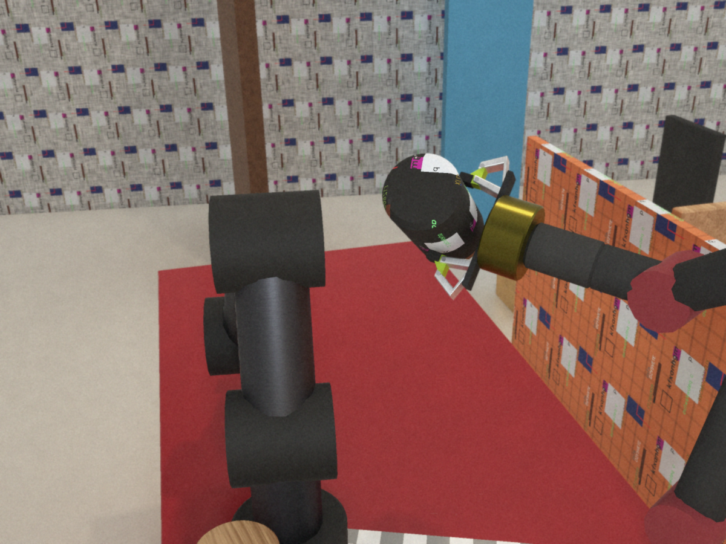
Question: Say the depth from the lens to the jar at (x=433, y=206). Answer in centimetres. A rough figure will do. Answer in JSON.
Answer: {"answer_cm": 70}

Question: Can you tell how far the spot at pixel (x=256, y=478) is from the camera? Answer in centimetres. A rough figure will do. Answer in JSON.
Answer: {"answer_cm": 75}

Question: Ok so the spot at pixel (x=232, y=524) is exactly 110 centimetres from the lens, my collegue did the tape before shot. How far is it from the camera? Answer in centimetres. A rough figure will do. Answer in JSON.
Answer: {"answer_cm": 110}

